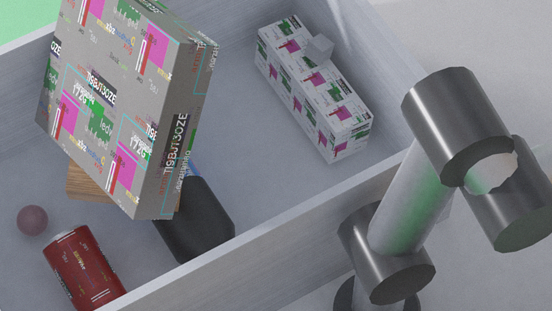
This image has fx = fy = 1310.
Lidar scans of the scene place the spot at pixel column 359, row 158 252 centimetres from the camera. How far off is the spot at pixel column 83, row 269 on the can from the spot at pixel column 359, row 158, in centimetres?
59 centimetres.
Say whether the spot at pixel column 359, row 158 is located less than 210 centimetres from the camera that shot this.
No.
